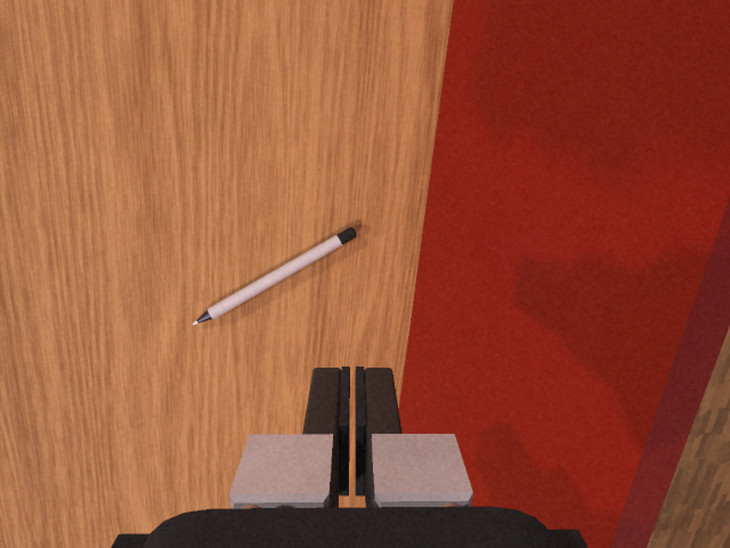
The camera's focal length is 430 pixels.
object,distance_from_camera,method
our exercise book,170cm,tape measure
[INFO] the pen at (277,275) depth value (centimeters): 26.2
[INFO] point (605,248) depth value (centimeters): 15.5
